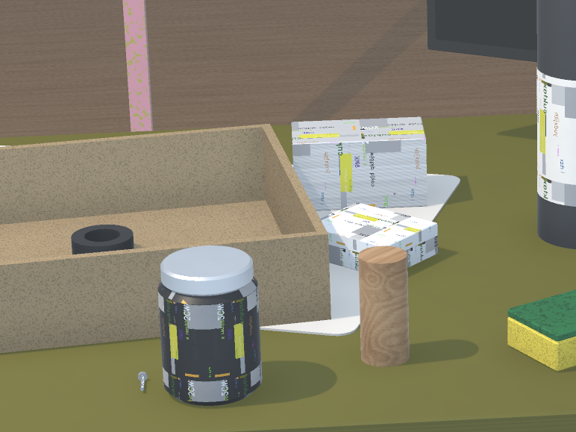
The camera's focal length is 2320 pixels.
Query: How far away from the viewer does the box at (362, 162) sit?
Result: around 2.14 metres
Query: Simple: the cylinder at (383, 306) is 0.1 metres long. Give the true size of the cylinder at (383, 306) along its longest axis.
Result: 0.1 metres
